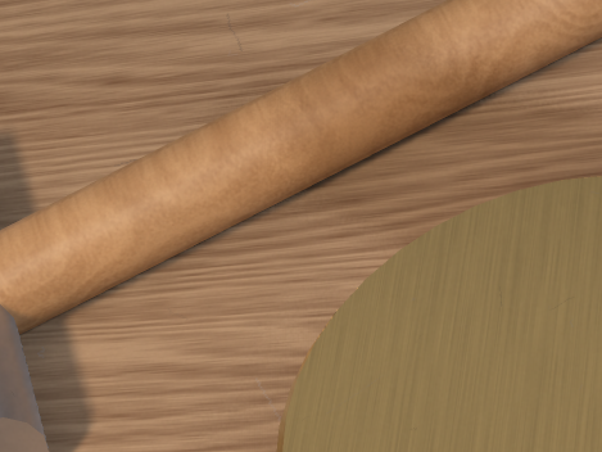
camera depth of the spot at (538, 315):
36.8 cm.
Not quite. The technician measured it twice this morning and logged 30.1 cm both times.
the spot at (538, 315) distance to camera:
30.1 cm.
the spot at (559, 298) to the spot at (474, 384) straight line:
1.5 cm.
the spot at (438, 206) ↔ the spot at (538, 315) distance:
19 cm.
